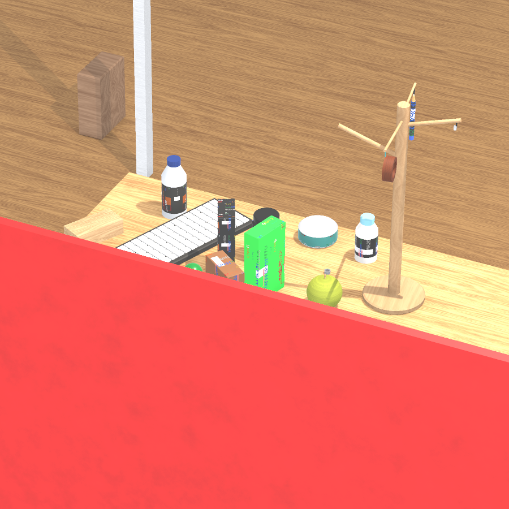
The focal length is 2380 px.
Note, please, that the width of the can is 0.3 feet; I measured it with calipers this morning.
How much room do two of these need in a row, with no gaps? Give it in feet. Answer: 0.6 feet
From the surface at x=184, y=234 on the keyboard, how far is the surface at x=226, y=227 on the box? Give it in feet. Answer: 0.7 feet
